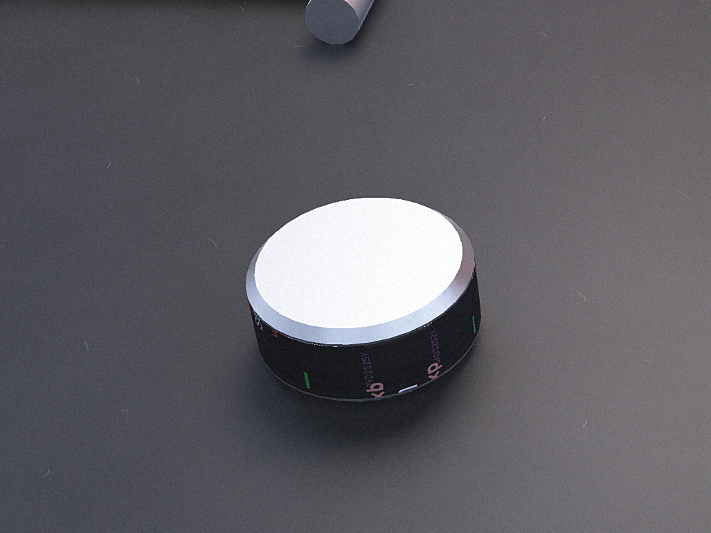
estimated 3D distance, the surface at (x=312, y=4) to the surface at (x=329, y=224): 19.3 centimeters
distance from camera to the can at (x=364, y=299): 63.9 centimeters
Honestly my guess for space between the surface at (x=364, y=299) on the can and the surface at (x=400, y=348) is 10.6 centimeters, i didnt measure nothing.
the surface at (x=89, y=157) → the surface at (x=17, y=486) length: 20.6 centimeters
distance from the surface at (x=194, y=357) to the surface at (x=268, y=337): 4.6 centimeters
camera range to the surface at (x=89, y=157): 80 centimeters
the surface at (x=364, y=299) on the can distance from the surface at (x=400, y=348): 2.3 centimeters
